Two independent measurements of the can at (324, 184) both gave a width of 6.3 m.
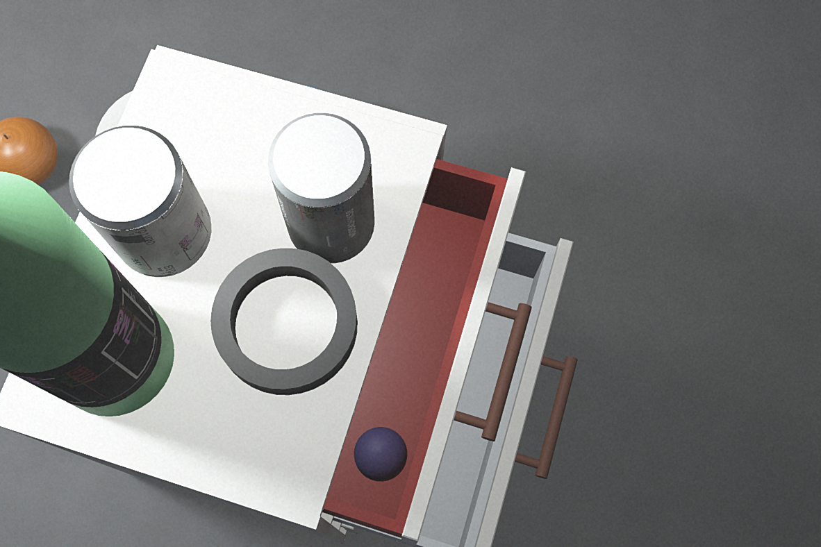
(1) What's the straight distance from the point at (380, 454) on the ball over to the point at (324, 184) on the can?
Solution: They're about 24.2 cm apart.
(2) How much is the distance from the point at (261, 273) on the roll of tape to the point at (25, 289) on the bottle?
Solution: Somewhere around 25.1 cm.
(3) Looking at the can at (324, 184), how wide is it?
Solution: It looks closer to 6.3 cm, so I'd double-check that 6.3 m.
